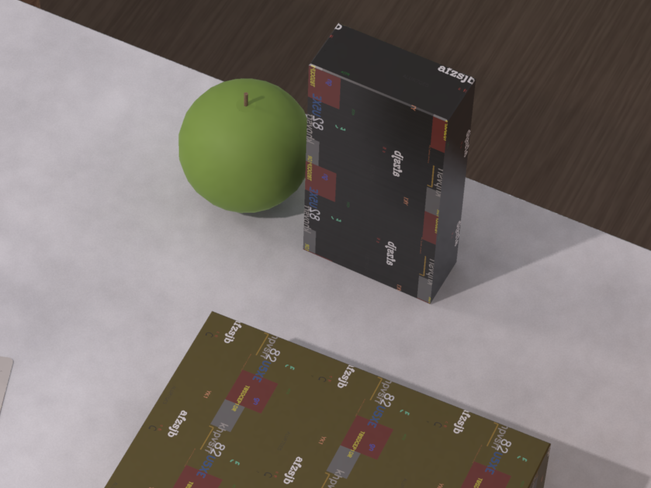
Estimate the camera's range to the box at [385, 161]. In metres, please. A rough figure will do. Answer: 1.5 m.
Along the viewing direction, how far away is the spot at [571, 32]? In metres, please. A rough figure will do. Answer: 3 m.
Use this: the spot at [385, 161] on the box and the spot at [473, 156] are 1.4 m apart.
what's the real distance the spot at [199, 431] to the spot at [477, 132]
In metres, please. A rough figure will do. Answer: 1.5 m.
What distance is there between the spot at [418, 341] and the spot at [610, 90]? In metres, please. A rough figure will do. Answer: 1.4 m.
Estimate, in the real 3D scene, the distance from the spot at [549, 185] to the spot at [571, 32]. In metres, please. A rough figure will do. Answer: 0.2 m.
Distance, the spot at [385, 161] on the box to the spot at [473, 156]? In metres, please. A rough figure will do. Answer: 1.4 m.
